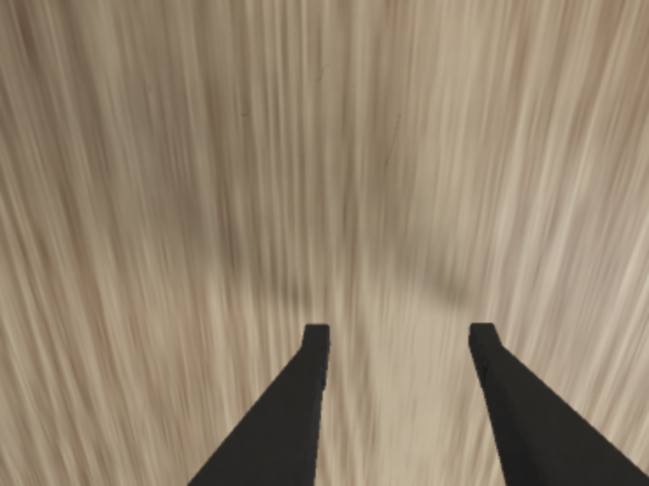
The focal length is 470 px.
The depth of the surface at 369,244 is 14.9 cm.
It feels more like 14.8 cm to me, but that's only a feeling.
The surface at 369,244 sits 14.9 cm from the camera.
